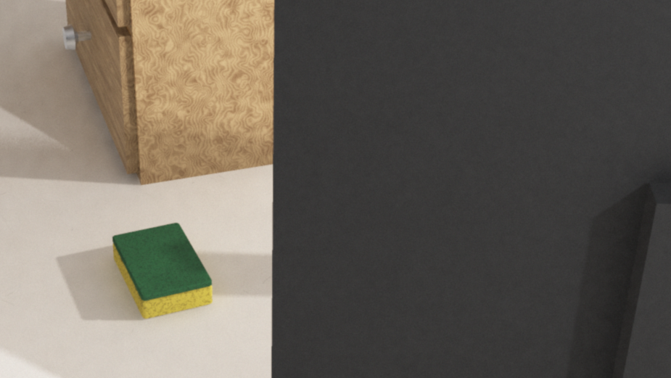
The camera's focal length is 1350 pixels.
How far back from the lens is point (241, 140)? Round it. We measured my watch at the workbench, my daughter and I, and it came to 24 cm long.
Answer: 139 cm
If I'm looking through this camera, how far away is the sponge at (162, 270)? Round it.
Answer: 121 cm
